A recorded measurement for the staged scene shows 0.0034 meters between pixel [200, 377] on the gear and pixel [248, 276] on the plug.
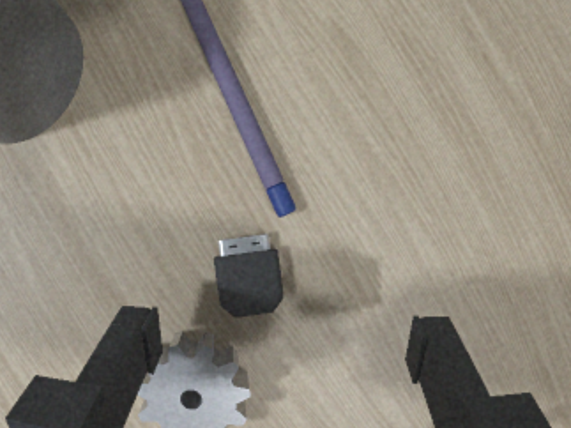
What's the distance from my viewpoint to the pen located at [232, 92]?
Roughly 0.2 meters.

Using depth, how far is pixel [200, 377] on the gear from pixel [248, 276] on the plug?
0.0034 meters can't be right. It looks like about 0.05 meters.

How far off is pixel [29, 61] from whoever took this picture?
Its depth is about 0.15 meters.

